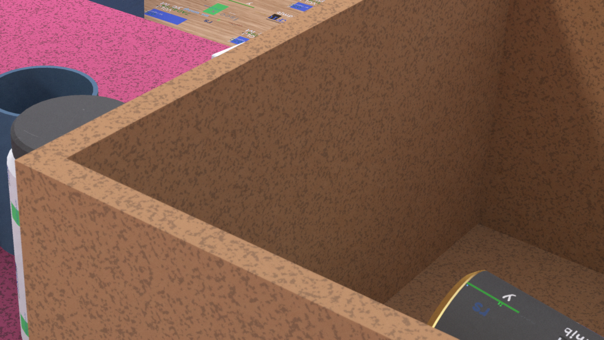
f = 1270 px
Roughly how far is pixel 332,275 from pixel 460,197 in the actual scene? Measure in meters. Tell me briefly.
About 0.146 m.
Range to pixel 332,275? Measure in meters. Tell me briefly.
That's 0.709 m.
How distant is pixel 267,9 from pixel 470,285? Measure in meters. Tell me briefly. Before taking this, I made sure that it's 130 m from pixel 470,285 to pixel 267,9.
About 2.203 m, going by the photo. Is 130 m a typo?
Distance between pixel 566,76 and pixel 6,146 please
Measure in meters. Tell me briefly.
That's roughly 0.343 m.
